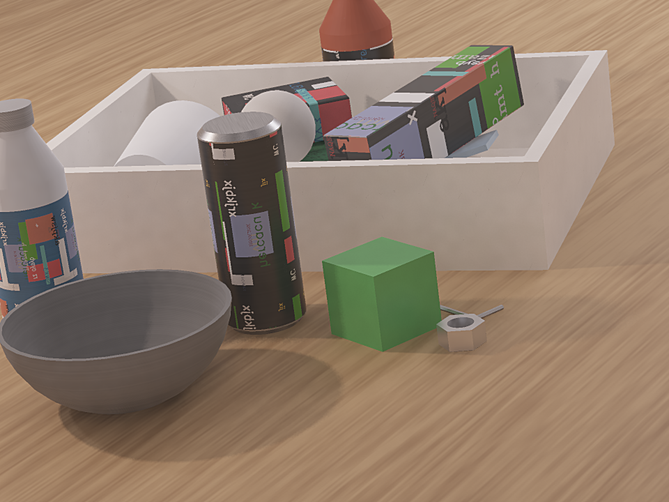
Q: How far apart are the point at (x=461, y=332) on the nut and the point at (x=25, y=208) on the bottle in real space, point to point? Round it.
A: Around 0.3 metres.
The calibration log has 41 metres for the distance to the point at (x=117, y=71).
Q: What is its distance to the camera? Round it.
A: It looks closer to 2 metres, so I'd double-check that 41 metres.
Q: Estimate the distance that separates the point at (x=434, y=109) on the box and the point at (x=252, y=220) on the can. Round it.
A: Around 0.2 metres.
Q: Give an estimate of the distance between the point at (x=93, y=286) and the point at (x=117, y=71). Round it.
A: Around 0.7 metres.
